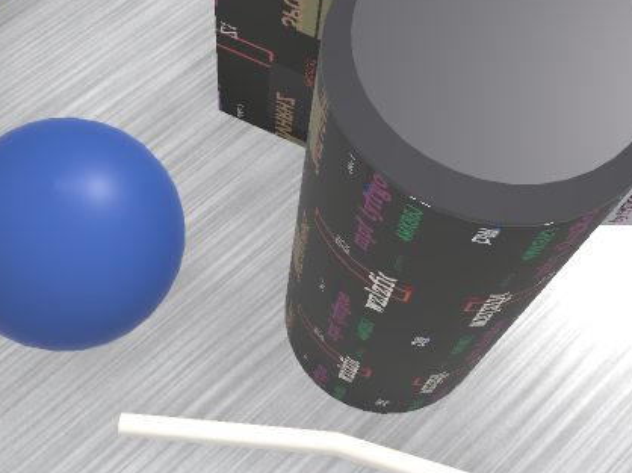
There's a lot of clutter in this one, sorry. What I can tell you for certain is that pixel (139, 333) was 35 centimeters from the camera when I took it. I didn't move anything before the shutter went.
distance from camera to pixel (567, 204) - 18.1 centimeters
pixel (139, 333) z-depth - 35 centimeters
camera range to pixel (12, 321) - 29.4 centimeters
